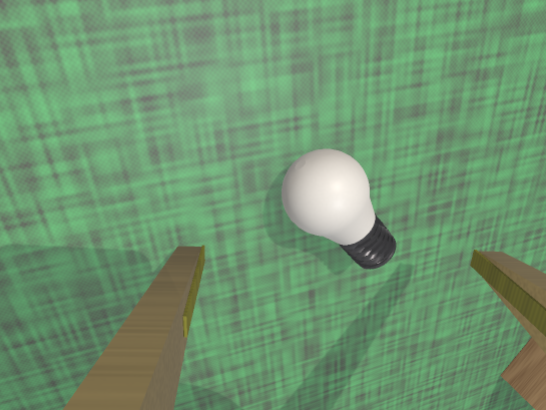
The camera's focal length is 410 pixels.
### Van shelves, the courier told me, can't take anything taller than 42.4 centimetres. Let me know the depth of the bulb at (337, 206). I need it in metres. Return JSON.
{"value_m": 0.1}

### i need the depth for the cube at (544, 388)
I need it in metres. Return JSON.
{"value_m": 0.186}

